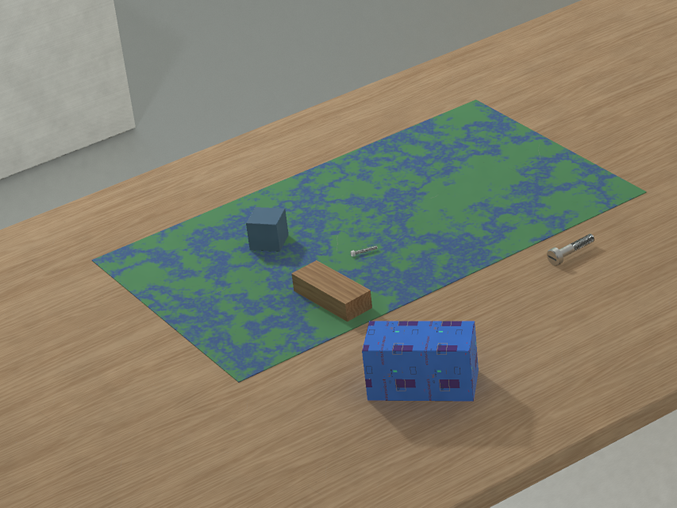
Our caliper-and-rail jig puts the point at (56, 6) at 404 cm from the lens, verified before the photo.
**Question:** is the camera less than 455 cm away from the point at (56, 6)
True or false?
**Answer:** true

